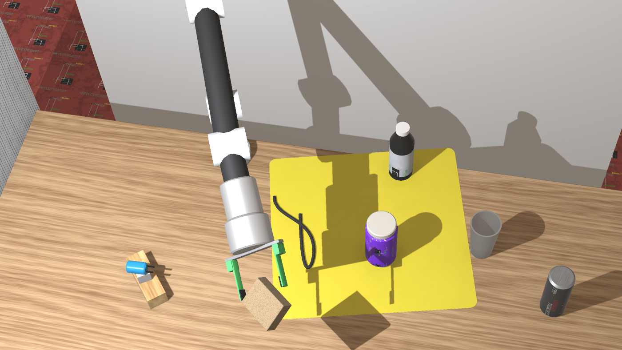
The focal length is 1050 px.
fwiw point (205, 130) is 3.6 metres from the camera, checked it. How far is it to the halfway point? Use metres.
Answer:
1.8 metres
